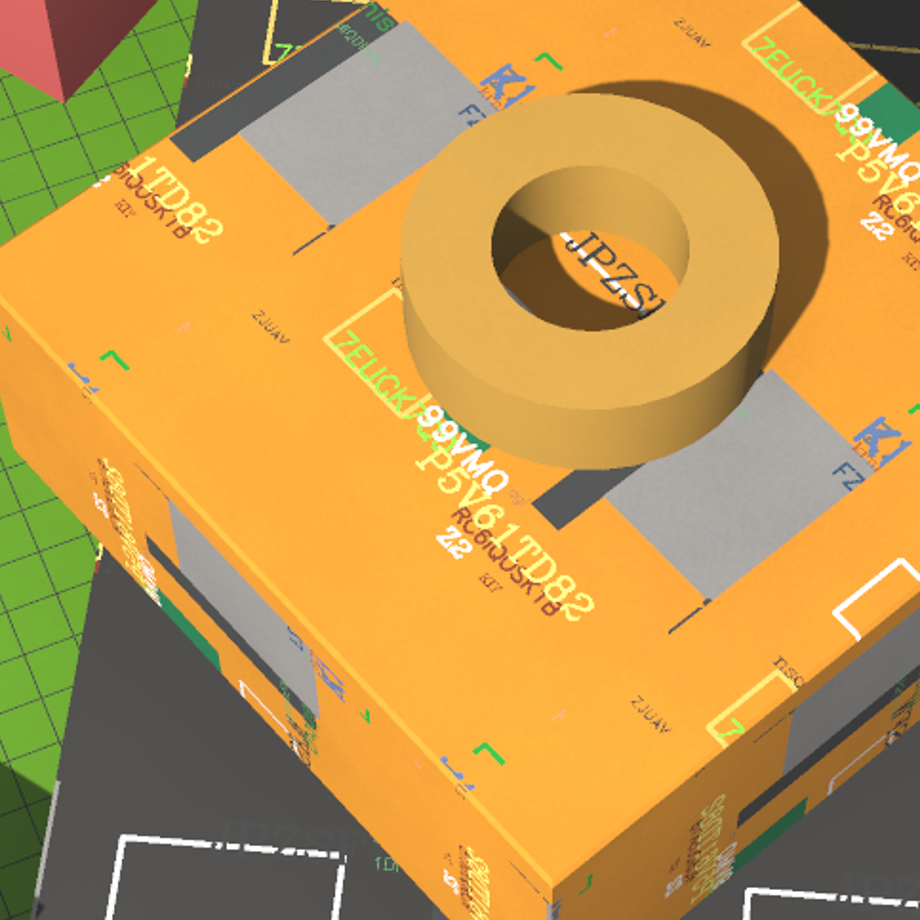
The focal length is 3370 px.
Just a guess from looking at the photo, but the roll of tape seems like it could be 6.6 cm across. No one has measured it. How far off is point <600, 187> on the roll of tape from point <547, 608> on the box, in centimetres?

around 7.3 cm

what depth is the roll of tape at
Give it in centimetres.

around 55.5 cm

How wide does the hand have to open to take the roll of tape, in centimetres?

around 6 cm

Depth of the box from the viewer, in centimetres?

around 53.1 cm

